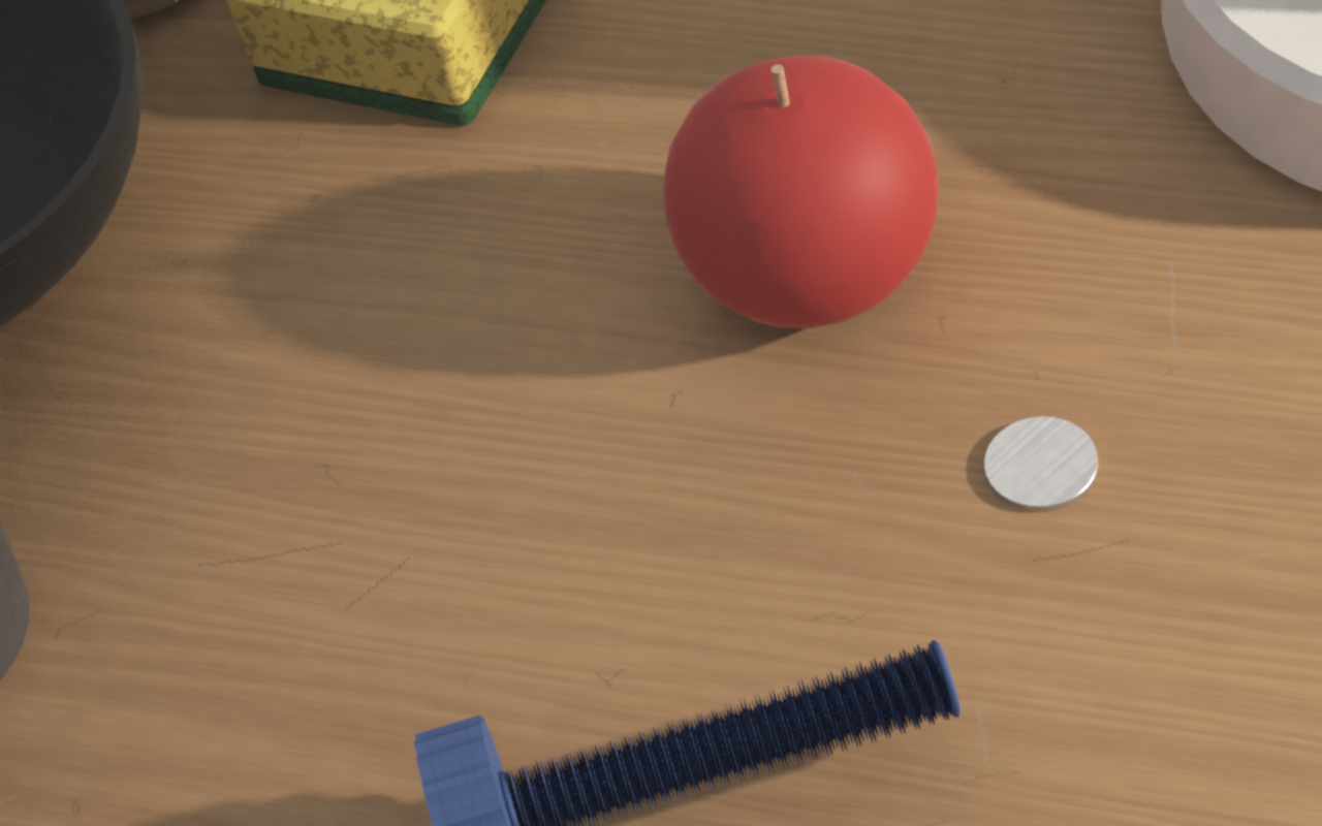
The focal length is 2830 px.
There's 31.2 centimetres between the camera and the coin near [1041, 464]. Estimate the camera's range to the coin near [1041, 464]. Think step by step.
Distance from the camera: about 31.2 cm, as given
So the depth is 31.2 cm.
